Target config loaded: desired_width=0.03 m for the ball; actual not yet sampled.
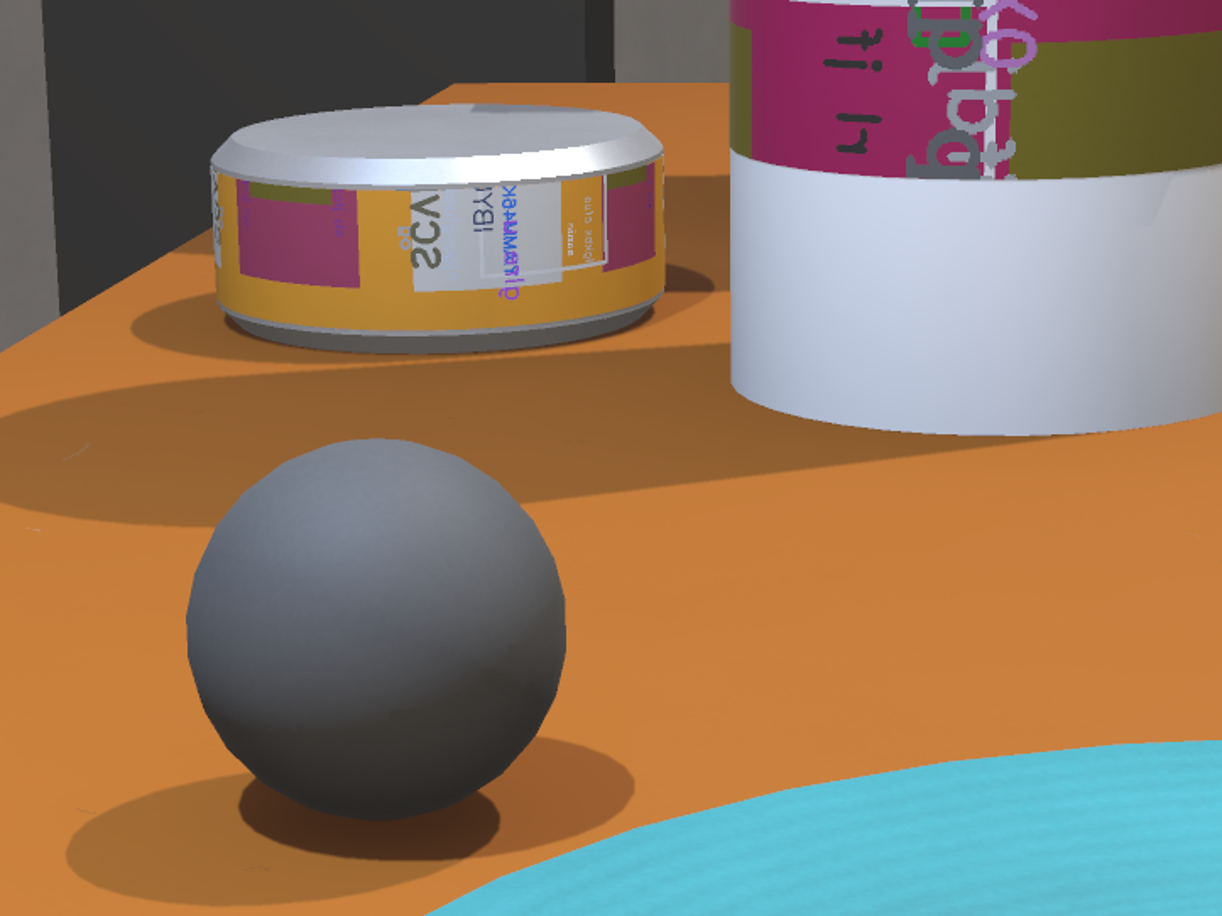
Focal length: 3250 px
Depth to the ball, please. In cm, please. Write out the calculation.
Real size: about 3.9 cm
Edge pixels: (186, 630), (565, 630)
Apparent size = 565 - 186 = 379 px
Depth = focal length * real size / apparent size = 3250 * 3.9 / 379 = 33.4 cm
